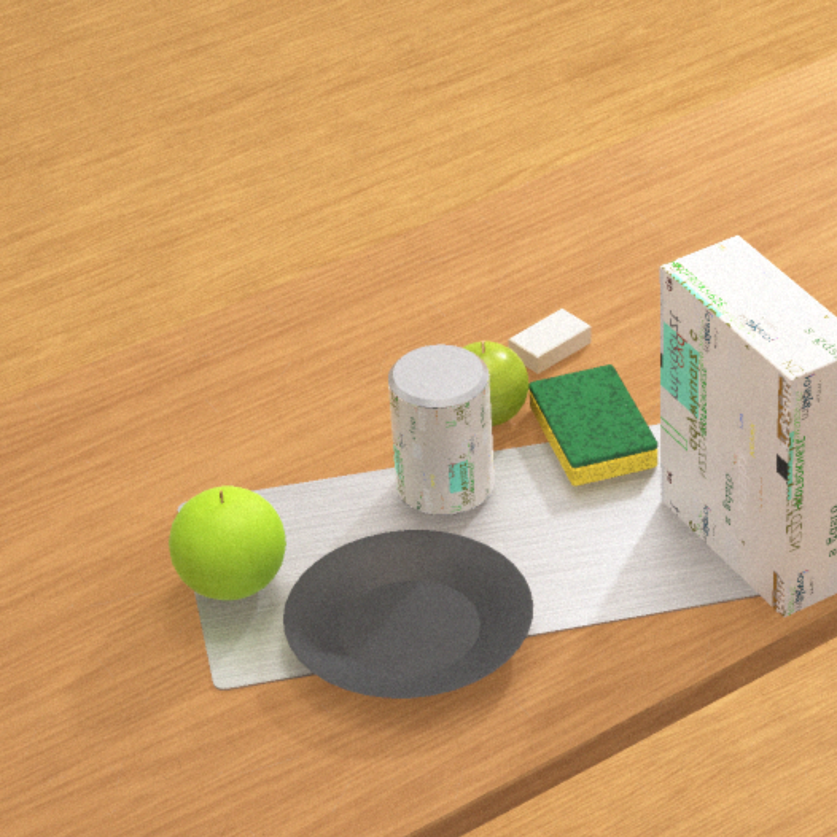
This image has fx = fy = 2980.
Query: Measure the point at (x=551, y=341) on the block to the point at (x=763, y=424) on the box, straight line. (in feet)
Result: 1.2
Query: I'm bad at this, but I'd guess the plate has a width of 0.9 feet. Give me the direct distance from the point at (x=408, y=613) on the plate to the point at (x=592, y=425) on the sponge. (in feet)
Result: 0.8
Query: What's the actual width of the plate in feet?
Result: 0.6
